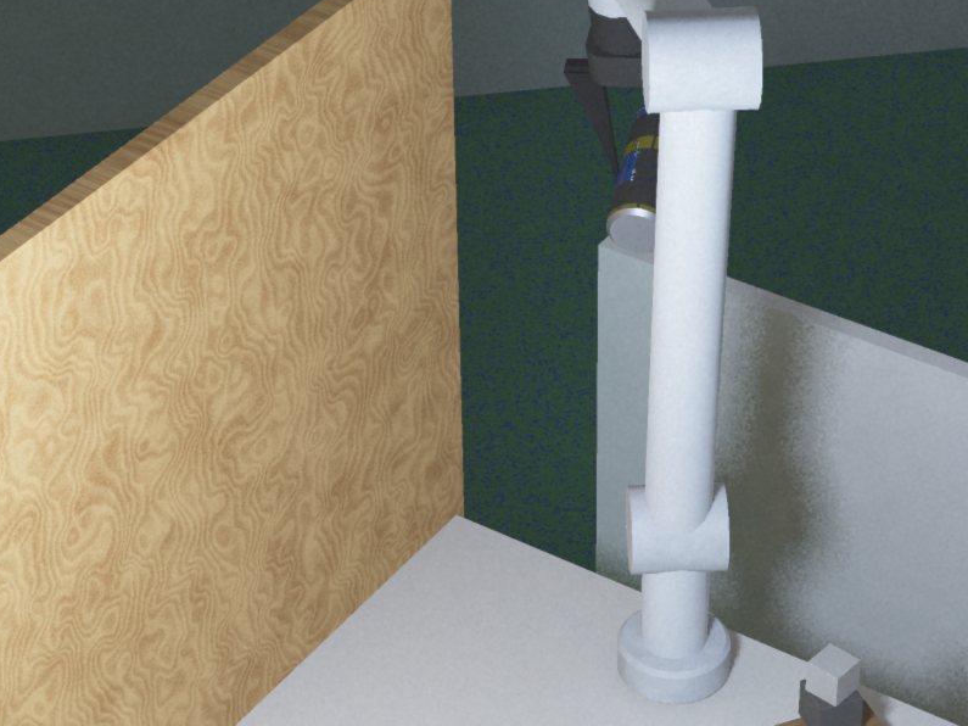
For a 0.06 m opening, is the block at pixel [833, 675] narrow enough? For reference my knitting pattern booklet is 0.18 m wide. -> yes
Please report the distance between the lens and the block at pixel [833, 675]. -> 2.49 m
